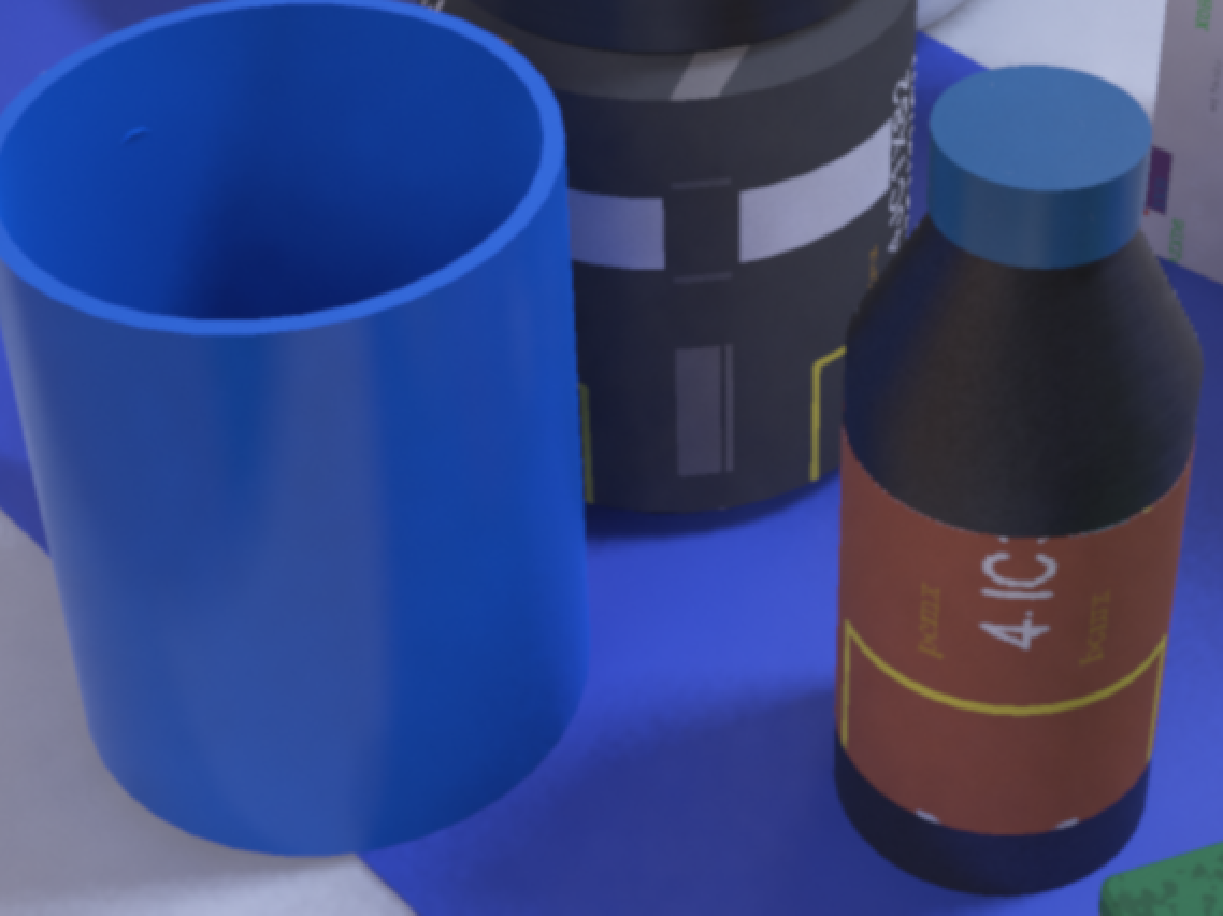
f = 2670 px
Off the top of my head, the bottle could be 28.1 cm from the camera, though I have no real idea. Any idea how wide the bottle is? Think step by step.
Depth ≈ 38.6 cm
Endpoints: (840, 473), (1188, 487)
Span in the image = sqrt((1188 - 840)^2 + (487 - 473)^2) = 348 px
Actual span = depth * span in the image / focal length = 38.6 * 348 / 2670 = 5.0 cm
